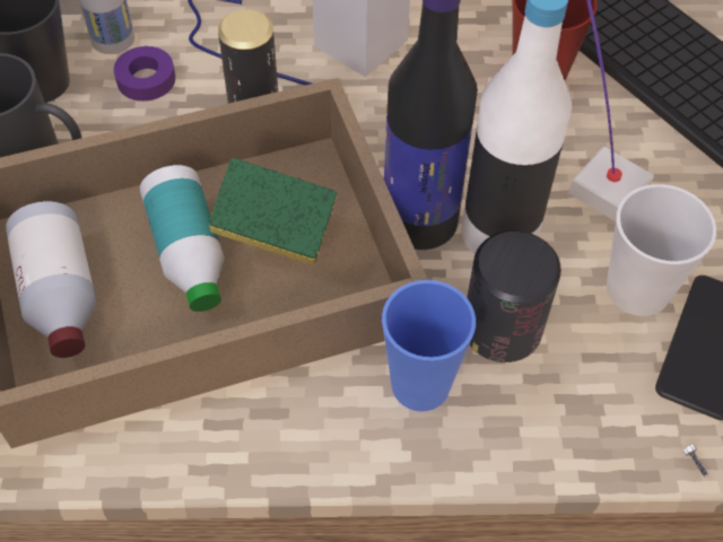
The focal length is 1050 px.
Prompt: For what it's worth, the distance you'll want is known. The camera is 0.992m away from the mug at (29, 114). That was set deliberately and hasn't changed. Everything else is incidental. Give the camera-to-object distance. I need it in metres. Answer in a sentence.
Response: Measured from the camera, the mug at (29, 114) is 0.992 meters away.

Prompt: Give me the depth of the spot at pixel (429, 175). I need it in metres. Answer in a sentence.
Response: The range from the camera to the spot at pixel (429, 175) is 0.929 meters.

